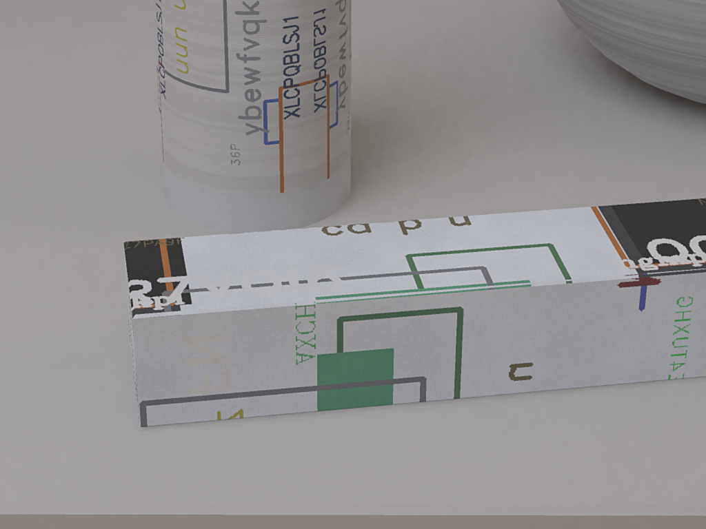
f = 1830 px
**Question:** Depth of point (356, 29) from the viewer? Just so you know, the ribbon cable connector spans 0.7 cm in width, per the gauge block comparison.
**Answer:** ~78 cm

